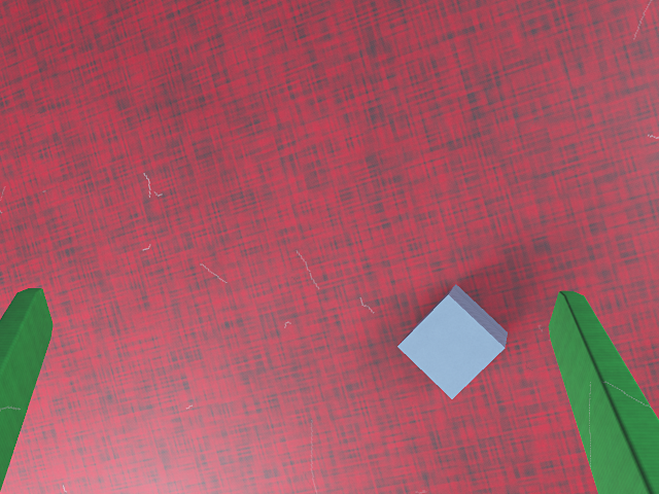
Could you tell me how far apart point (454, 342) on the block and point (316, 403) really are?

approx. 8.5 cm

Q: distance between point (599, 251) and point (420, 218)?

approx. 7.7 cm

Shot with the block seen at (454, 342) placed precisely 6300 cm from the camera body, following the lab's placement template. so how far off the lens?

Roughly 30.6 cm. The 6300 cm figure must have the wrong number or unit.

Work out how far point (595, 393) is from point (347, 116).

approx. 26.9 cm

